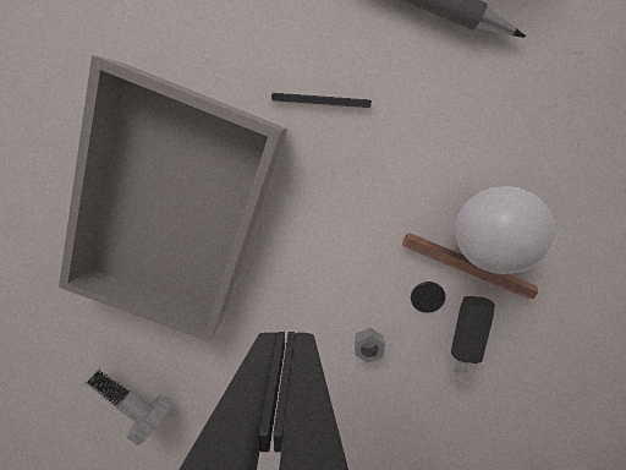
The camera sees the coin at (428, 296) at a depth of 7.6 inches.
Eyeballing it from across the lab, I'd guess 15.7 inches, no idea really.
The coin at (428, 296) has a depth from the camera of 7.6 inches.
